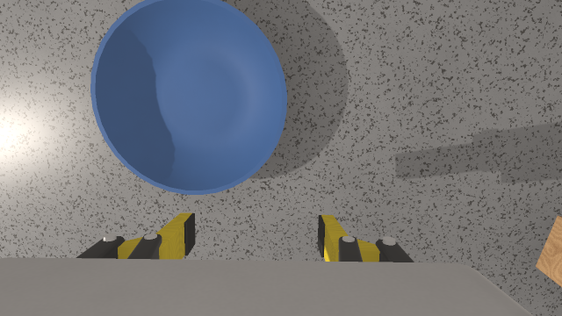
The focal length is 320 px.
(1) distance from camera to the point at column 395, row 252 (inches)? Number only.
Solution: 4.4
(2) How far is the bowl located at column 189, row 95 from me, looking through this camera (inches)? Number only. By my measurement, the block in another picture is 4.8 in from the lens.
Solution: 8.7
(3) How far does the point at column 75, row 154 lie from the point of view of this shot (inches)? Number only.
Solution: 9.4
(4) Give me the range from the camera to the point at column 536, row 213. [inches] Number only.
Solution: 9.1
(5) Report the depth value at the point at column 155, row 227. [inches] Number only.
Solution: 9.8
